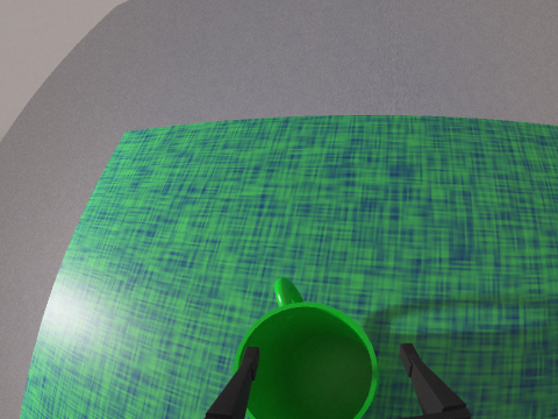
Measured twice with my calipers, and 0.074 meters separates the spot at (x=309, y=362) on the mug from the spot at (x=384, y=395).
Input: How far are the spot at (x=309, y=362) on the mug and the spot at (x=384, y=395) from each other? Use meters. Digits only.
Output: 0.074
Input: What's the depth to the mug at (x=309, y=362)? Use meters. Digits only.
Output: 0.279
